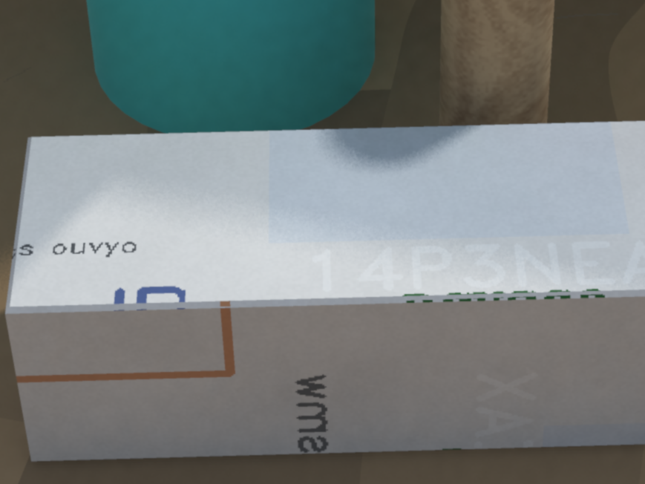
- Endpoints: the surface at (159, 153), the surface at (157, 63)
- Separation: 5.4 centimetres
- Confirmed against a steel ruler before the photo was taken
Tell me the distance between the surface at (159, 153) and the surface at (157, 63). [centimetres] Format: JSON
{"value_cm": 5.4}
